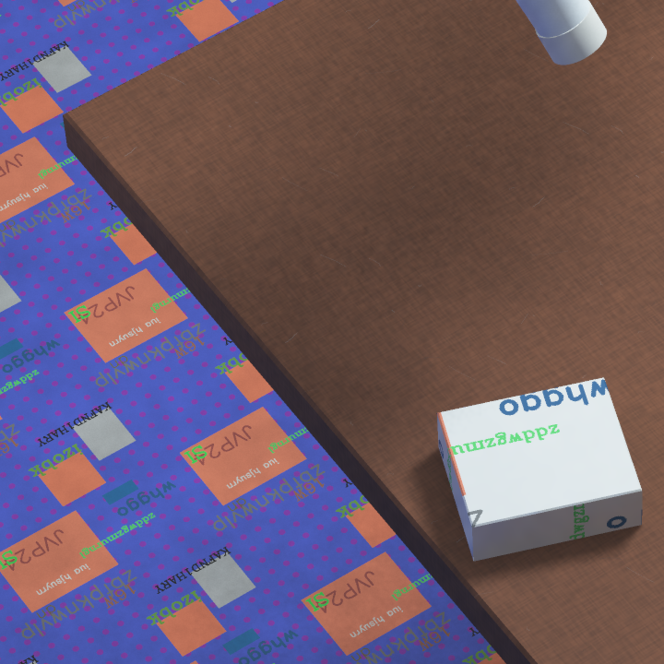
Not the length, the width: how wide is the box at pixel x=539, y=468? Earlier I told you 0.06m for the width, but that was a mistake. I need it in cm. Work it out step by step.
Depth ~ 228.7 cm
Edges: (451, 488), (627, 449)
Size in pixels = sqrt((627 - 451)**2 + (488 - 449)**2) = 180 px
Focal length ~ 4660 px
Real size = depth * size in pixels / focal length = 228.7 * 180 / 4660 = 8.8 cm
